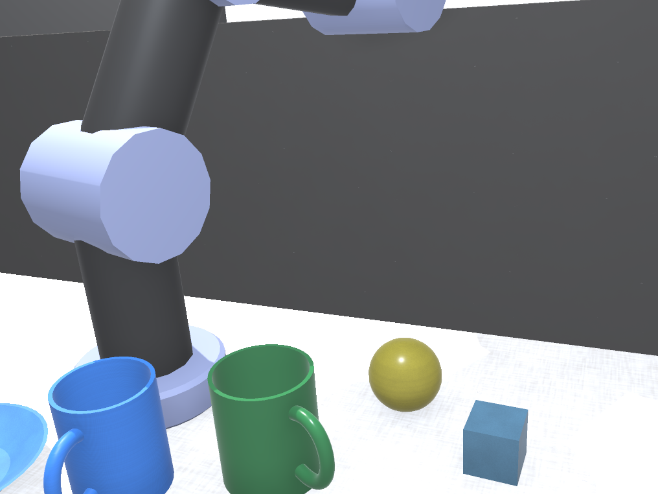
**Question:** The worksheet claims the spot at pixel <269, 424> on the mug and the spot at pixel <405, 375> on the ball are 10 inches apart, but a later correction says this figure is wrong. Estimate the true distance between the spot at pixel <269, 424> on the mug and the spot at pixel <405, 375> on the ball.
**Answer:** Approximately 5 inches.

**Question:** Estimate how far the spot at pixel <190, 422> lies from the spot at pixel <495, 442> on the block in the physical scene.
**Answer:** Approximately 9.9 inches.

